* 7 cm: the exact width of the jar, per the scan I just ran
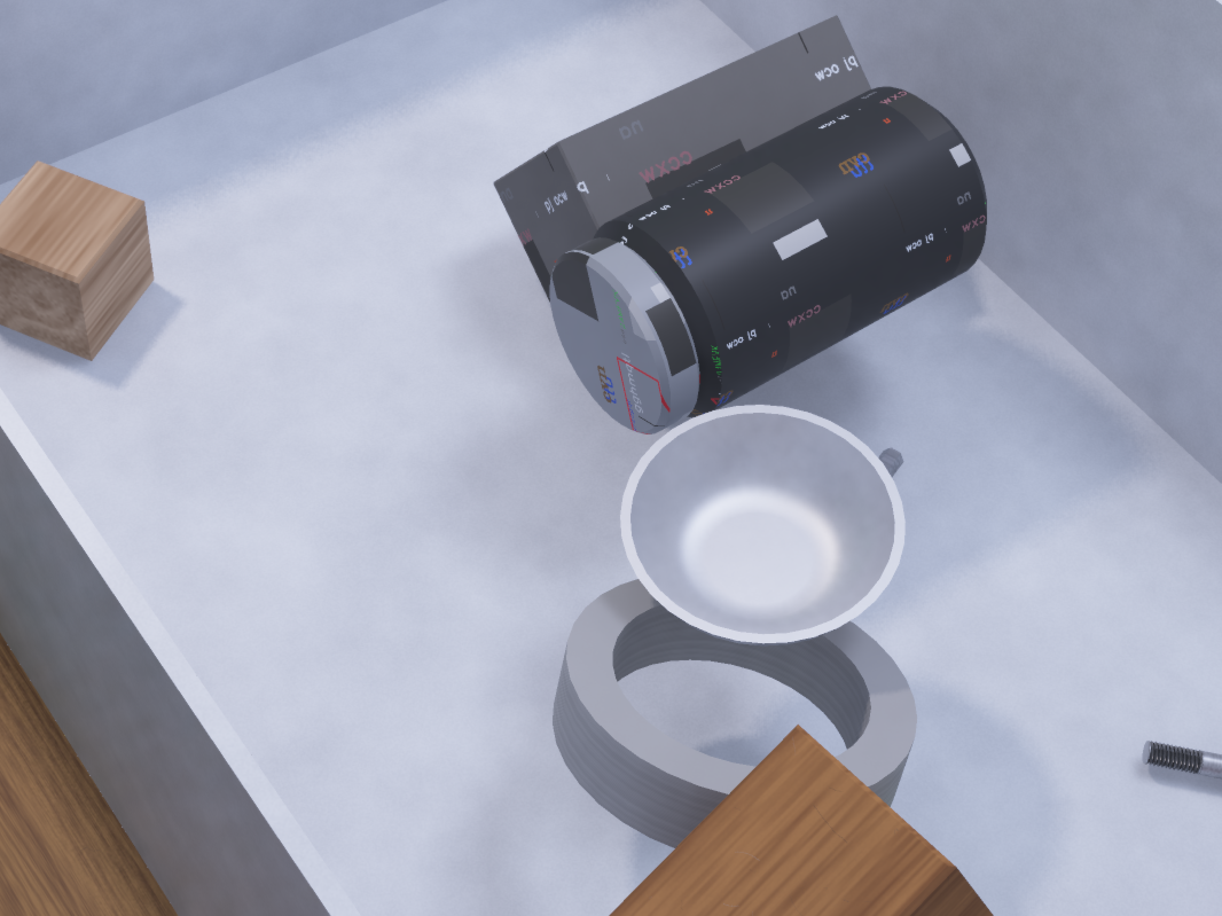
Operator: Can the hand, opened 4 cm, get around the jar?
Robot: No.
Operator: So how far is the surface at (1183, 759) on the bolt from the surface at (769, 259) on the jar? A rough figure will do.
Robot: Approx. 21 cm.
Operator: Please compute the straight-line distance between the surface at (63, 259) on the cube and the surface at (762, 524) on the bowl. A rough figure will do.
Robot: Approx. 27 cm.
